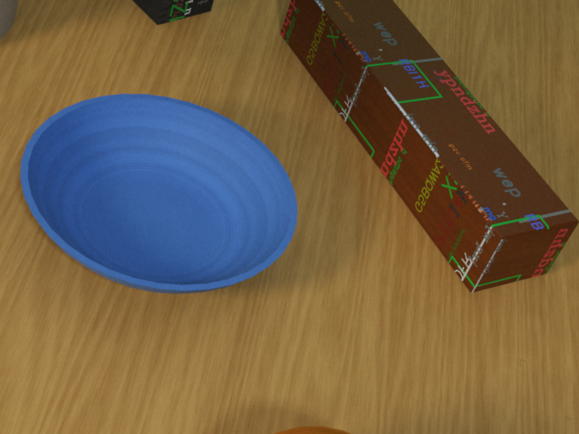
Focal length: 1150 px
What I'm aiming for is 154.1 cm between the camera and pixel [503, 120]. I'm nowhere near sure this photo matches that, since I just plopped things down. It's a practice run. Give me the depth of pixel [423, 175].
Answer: Around 54.8 cm.
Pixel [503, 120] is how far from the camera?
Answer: Around 63.9 cm.
